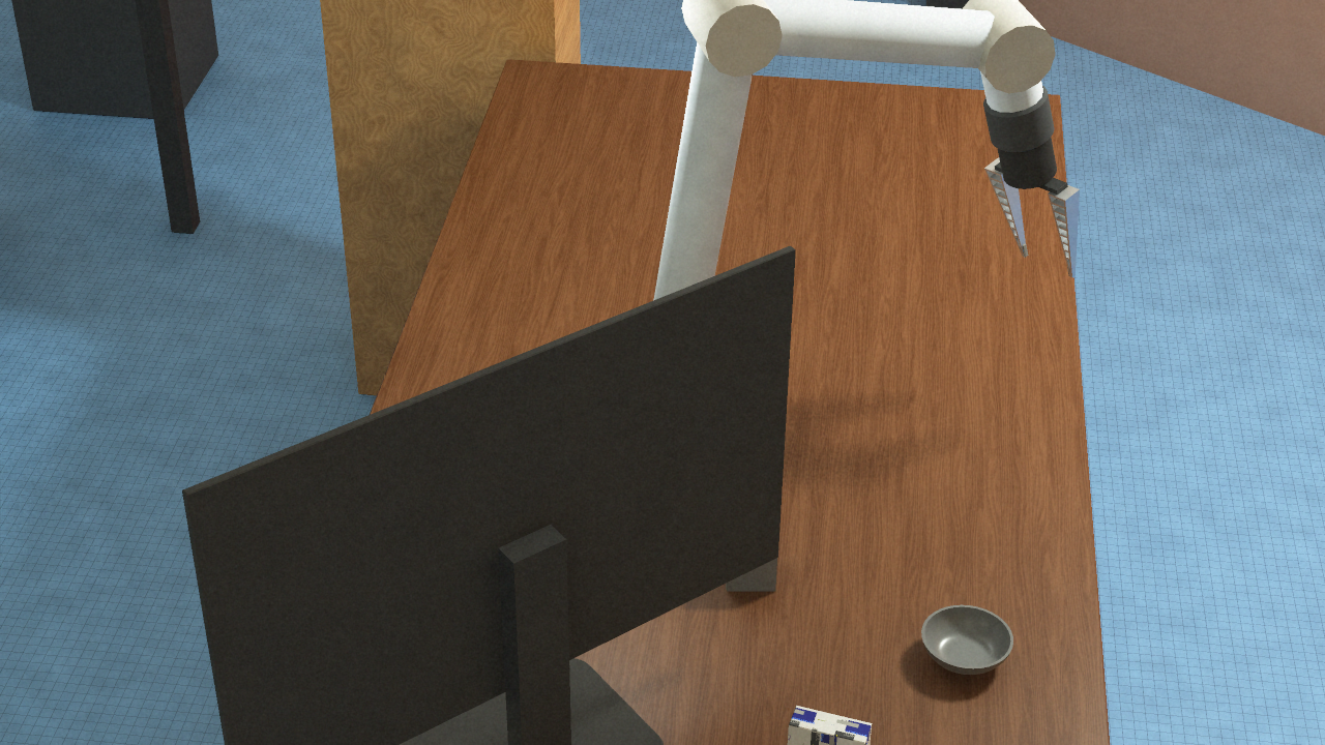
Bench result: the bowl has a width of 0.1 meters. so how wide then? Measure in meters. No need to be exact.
0.1 meters
